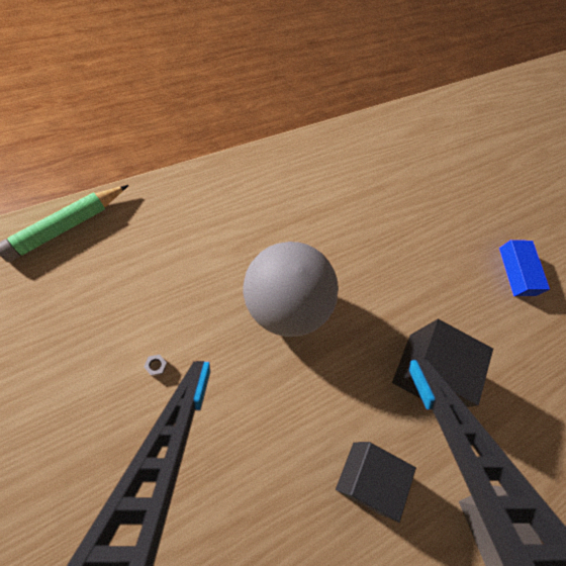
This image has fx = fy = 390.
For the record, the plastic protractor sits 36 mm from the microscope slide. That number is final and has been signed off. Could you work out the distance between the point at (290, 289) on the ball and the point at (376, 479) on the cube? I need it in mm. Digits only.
126
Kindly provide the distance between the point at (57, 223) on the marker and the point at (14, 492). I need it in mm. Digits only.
177
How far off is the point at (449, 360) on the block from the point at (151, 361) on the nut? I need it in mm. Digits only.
203
